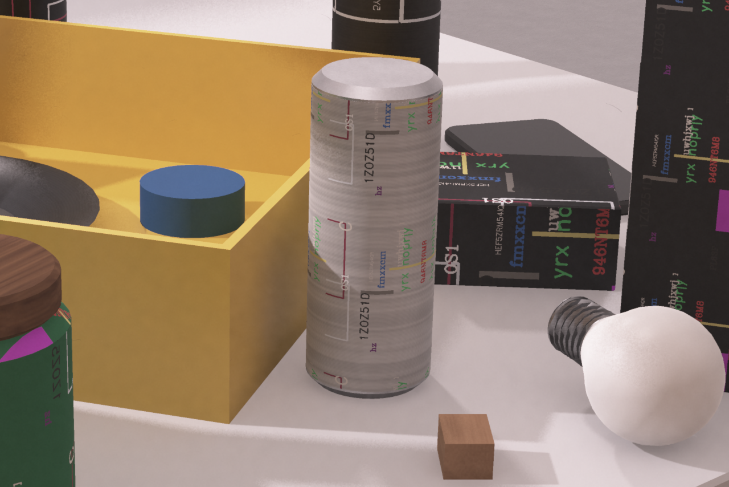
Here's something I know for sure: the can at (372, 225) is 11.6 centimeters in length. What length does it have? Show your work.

Real size = 11.6 cm (as stated)
Answer: 11.6 cm
